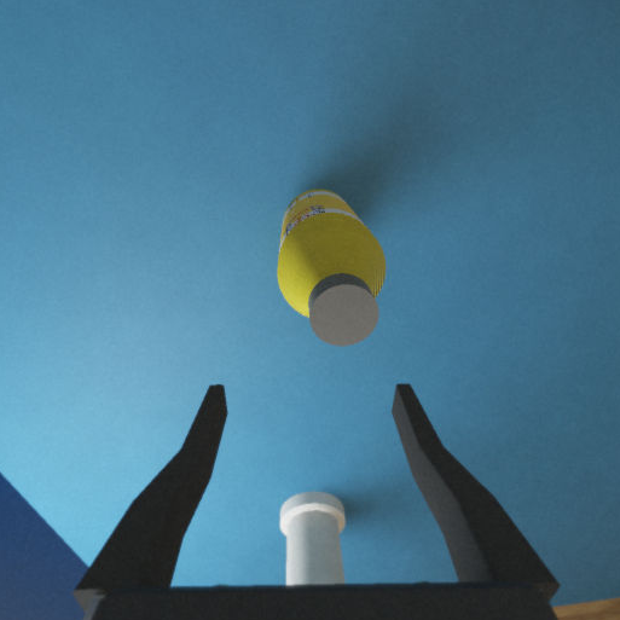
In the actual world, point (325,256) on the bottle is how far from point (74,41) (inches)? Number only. 9.6
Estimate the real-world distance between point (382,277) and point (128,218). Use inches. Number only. 9
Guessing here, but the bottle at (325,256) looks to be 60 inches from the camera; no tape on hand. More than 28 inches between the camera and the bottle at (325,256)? no
